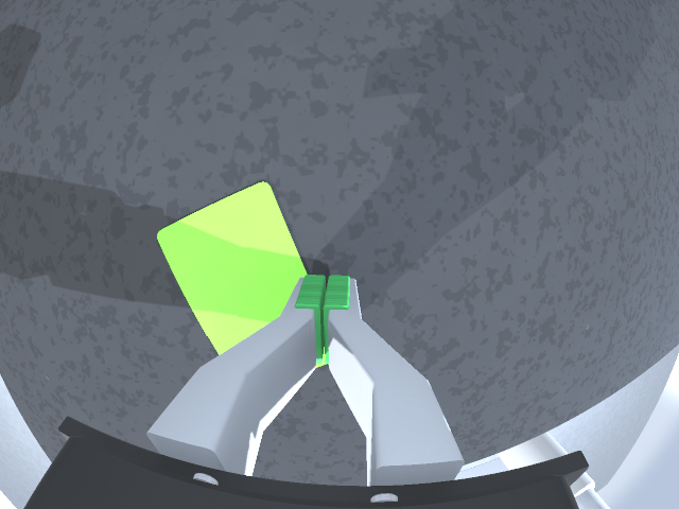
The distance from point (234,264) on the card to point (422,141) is 9.4 cm.
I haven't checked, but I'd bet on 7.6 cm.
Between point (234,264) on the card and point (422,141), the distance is 9.4 cm.
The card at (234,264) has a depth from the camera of 12.1 cm.
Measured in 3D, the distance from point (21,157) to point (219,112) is 12.1 cm.
